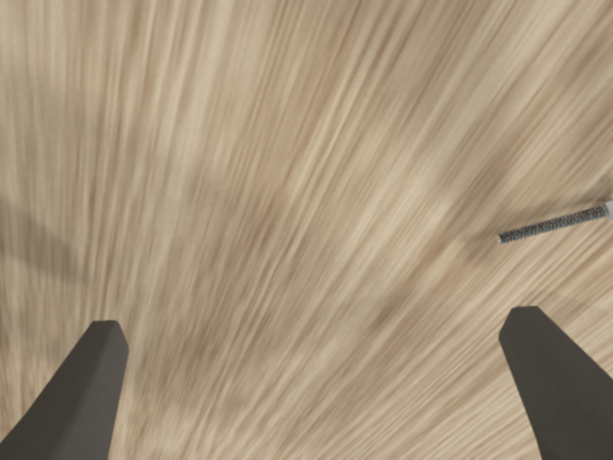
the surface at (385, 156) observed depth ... 9.8 cm
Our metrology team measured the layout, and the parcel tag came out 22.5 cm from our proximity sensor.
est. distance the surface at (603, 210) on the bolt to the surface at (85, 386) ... 12.3 cm
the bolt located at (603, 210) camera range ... 11 cm
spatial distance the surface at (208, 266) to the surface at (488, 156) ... 7.2 cm
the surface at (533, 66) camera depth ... 8.8 cm
